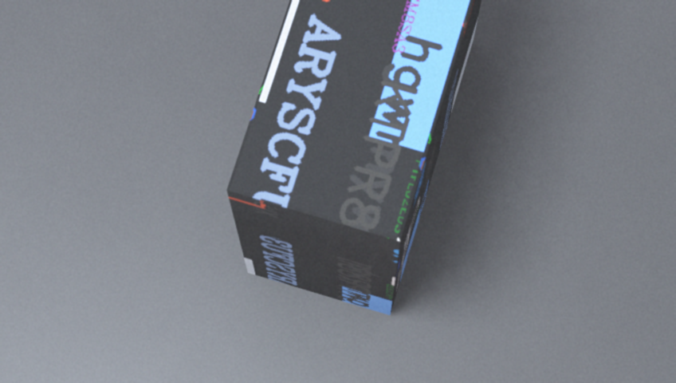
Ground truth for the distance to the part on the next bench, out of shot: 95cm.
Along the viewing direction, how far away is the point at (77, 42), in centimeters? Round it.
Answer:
53cm
